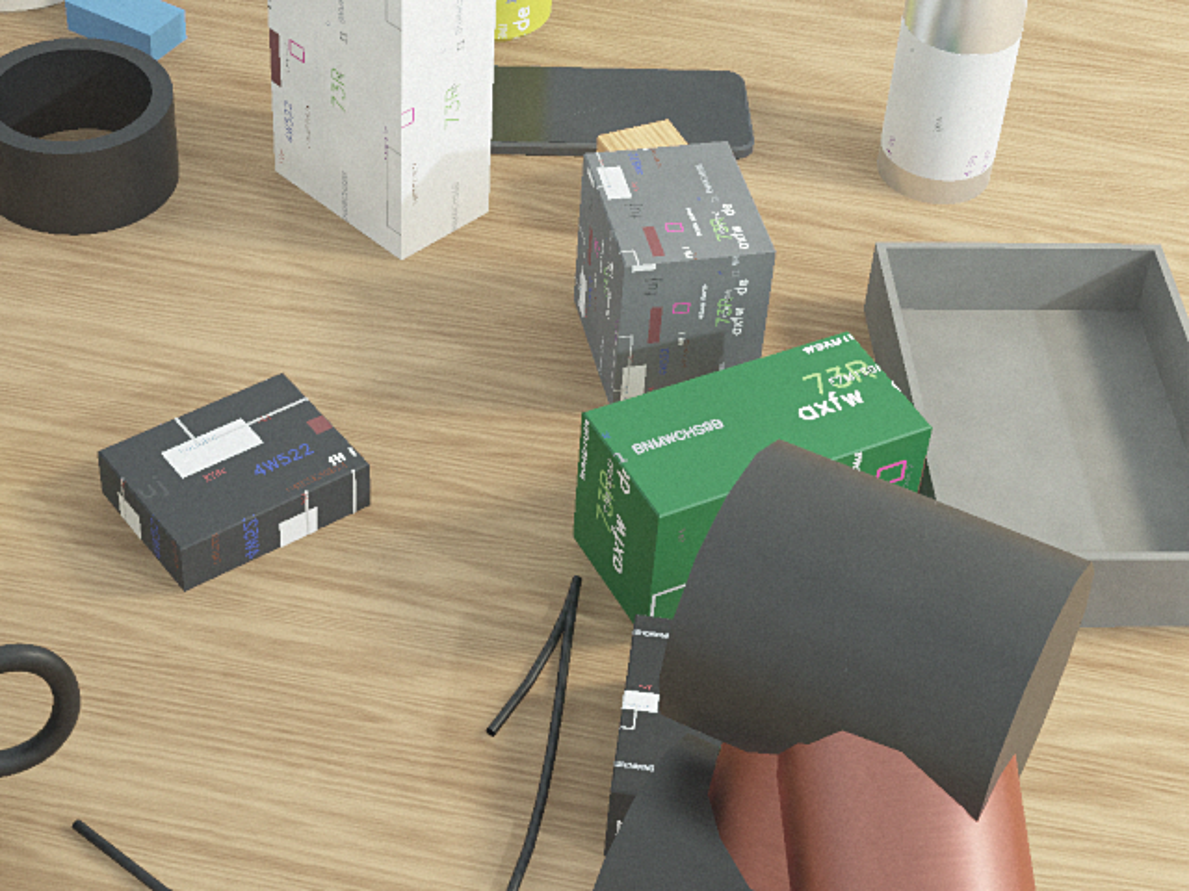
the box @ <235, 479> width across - 9.4 cm.
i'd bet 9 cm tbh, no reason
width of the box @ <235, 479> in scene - 9.4 cm.
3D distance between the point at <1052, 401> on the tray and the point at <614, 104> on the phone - 28.9 cm.
